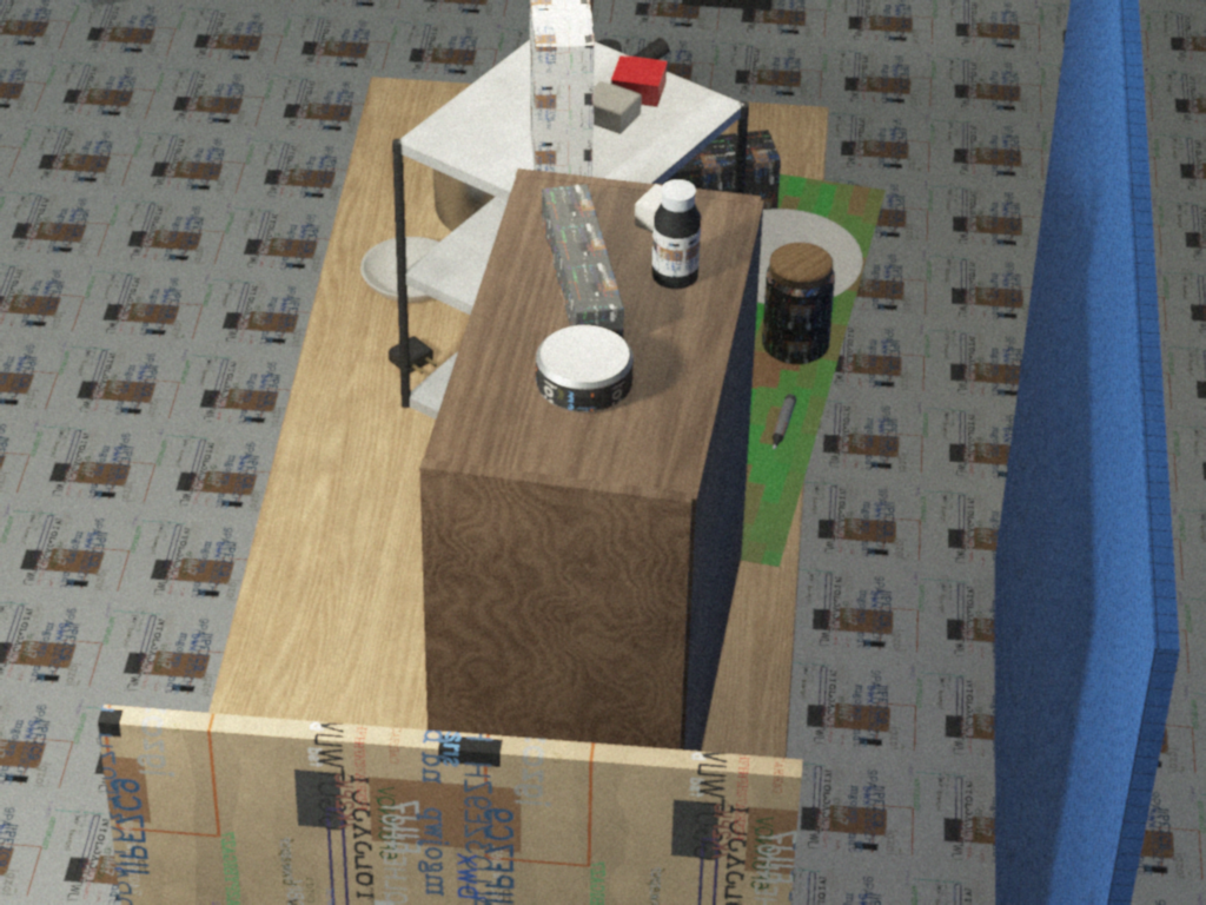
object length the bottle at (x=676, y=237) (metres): 0.1
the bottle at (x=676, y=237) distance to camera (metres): 2.86
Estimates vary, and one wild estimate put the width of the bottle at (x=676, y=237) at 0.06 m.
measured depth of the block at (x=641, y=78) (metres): 3.28
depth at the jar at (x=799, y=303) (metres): 3.47
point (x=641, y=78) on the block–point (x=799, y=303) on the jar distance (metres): 0.34
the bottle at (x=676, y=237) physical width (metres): 0.04
